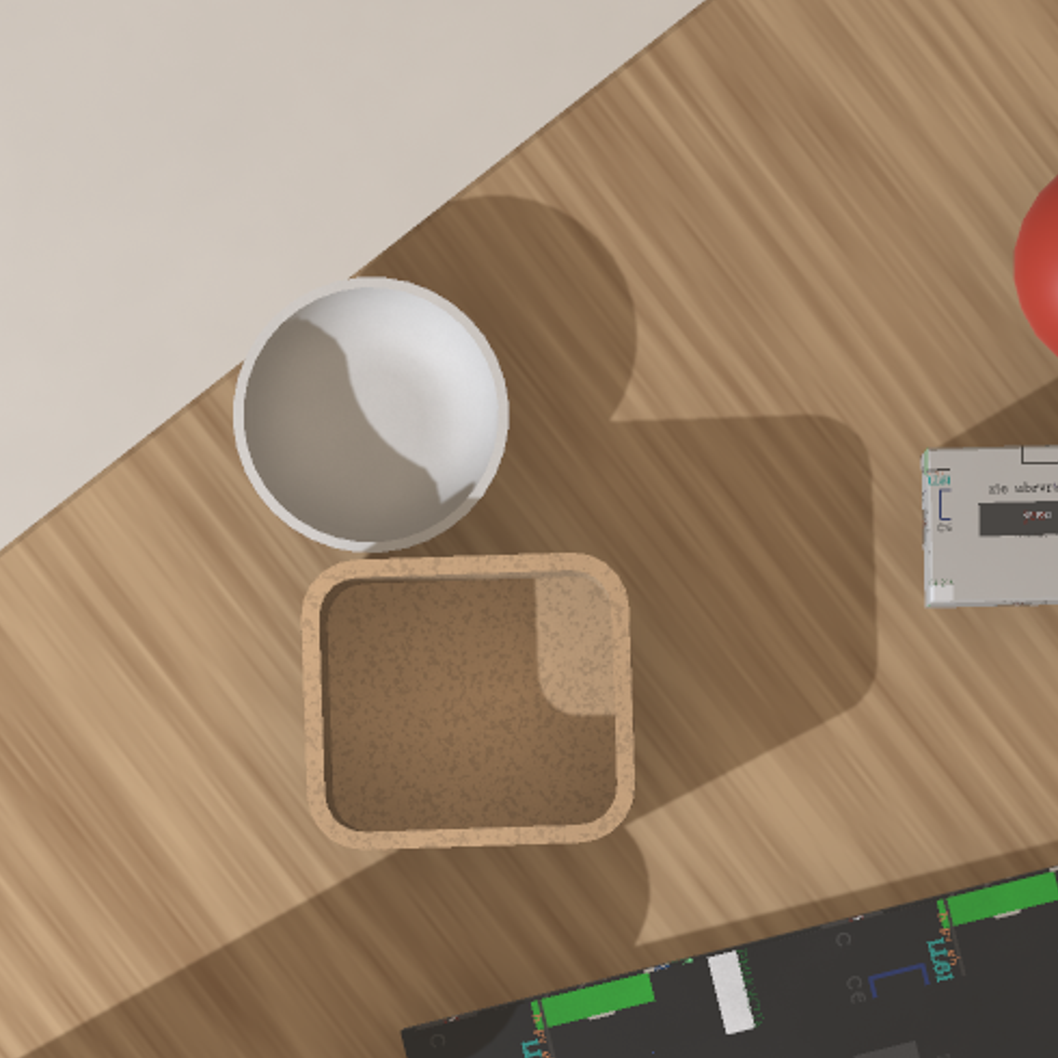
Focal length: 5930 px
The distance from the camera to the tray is 176 cm.
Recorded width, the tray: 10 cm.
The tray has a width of 10 cm.
